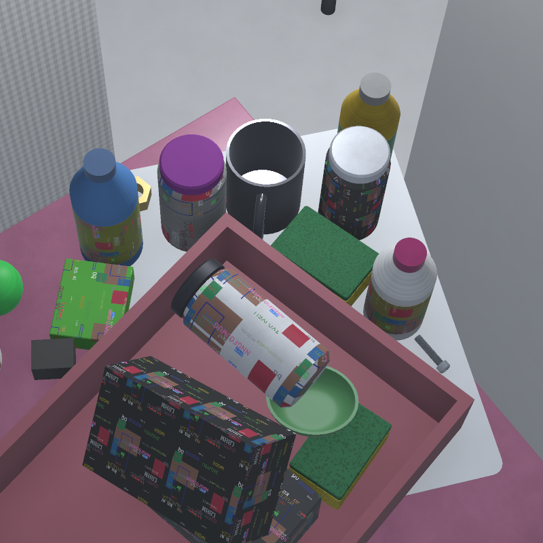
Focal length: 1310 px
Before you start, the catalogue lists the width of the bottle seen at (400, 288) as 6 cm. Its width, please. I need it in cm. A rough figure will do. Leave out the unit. 6
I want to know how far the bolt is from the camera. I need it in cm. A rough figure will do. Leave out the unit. 131
